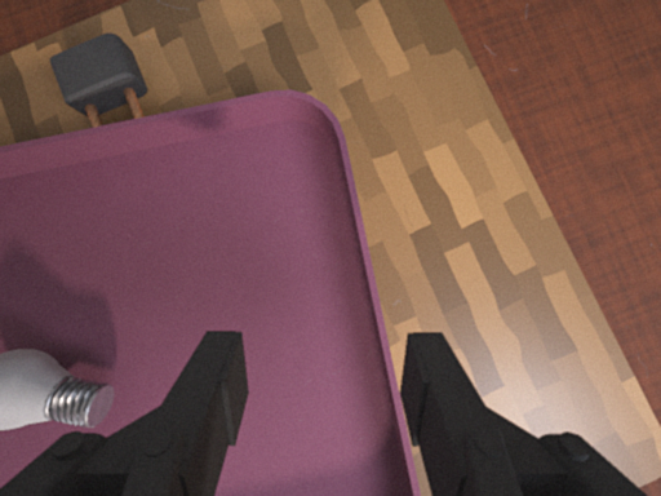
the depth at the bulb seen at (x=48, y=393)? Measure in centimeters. 13.5 centimetres
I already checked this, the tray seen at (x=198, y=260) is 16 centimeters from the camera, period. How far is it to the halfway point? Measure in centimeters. 8 centimetres
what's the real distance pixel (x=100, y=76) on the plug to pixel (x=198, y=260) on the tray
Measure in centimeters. 8.9 centimetres
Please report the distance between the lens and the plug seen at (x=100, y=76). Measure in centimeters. 15.2 centimetres
